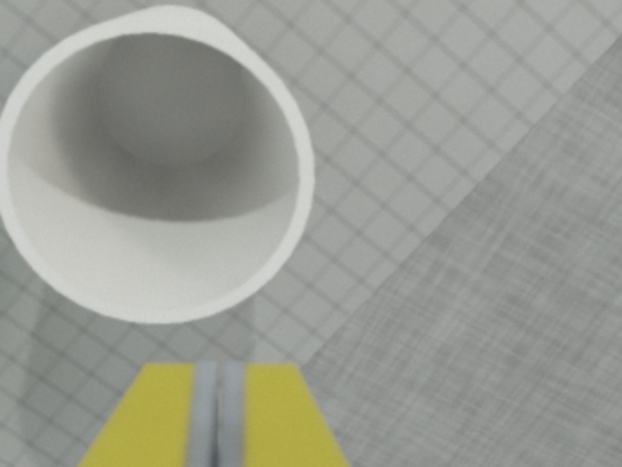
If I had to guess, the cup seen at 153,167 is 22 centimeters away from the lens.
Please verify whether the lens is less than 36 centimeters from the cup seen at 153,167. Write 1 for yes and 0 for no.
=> 1
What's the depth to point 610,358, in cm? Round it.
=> Point 610,358 sits about 33 centimeters away.
